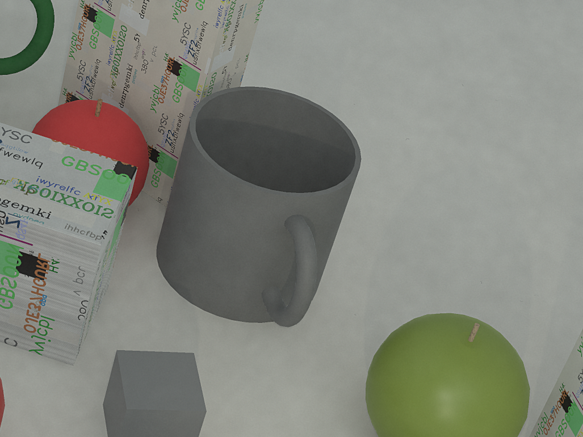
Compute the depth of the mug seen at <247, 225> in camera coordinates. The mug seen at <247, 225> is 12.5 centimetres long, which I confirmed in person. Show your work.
Actual size ≈ 12.5 cm (given)
Edges: (226, 317), (289, 92)
Size in the image = √((289 - 226)² + (317 - 92)²) = 234 px
Focal length ≈ 1670 px
Depth = focal length × actual size / size in the image = 1670 × 12.5 / 234 = 89.2 cm
